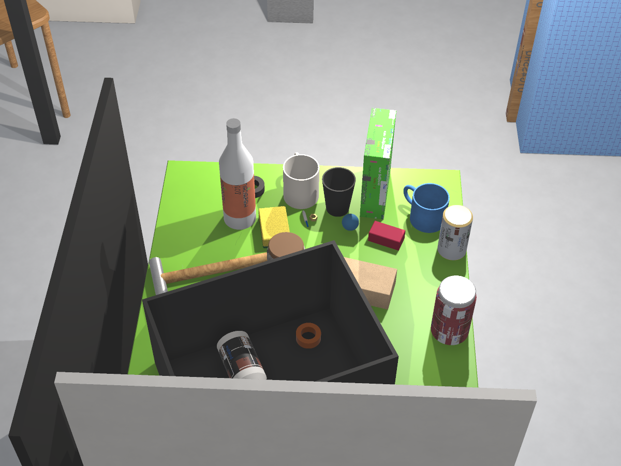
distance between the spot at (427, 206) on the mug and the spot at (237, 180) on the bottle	1.6 feet
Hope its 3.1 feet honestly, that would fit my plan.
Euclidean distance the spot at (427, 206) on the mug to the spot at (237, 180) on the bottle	1.6 feet
